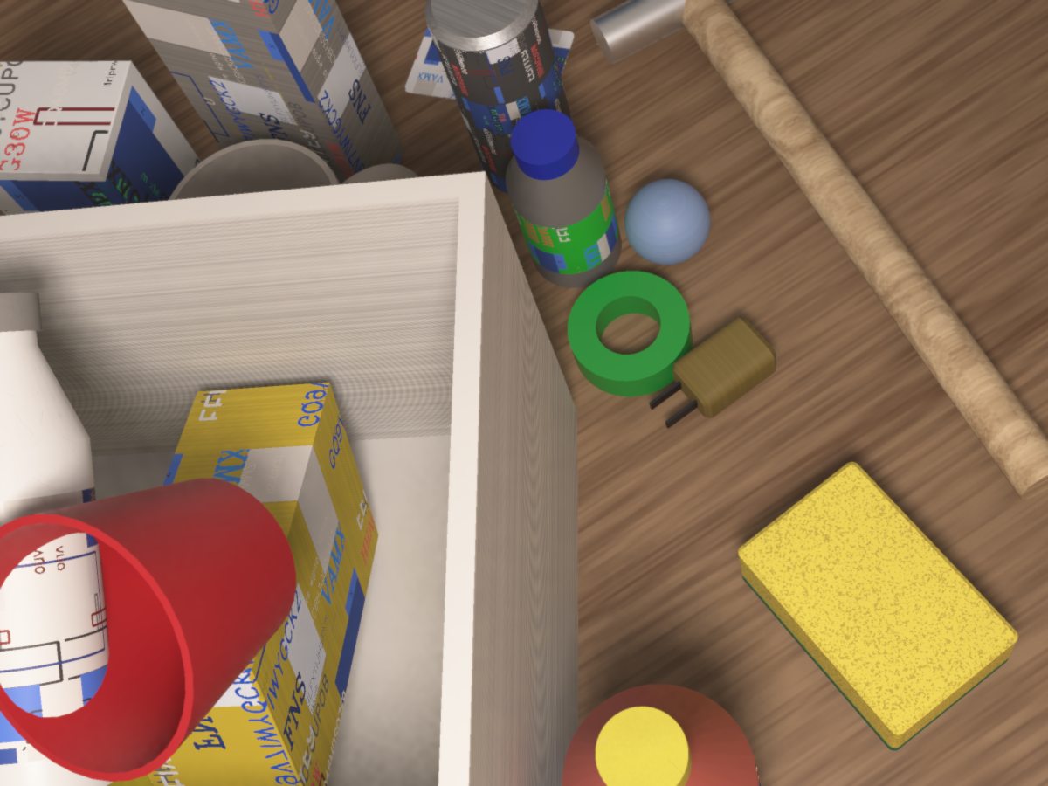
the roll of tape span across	59 mm
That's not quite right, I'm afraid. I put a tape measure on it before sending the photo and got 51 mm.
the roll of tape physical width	51 mm
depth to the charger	593 mm
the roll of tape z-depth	623 mm
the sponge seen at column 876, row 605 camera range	529 mm
